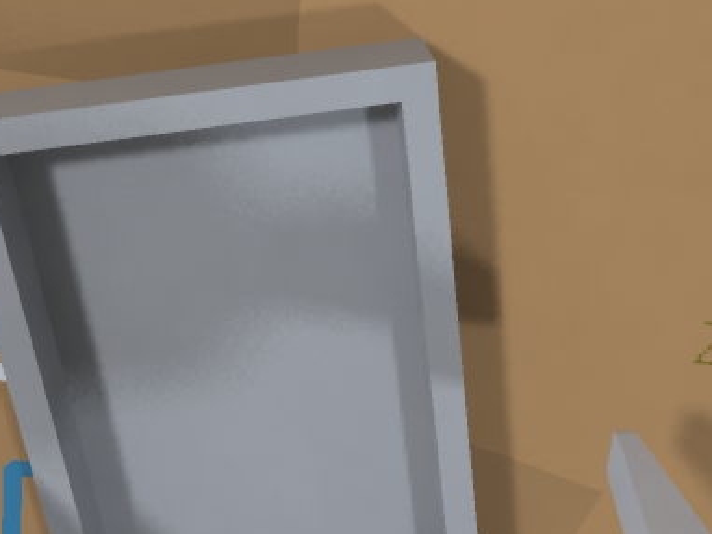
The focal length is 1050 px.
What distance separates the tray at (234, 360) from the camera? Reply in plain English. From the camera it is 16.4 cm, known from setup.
Along the camera's viewing axis, the tray at (234, 360) is 16.4 cm out.
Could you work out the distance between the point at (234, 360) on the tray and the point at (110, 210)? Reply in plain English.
In the real scene, the point at (234, 360) on the tray and the point at (110, 210) are separated by 3.1 cm, point to point.
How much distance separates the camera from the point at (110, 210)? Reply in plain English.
The point at (110, 210) has a depth from the camera of 15.2 cm.
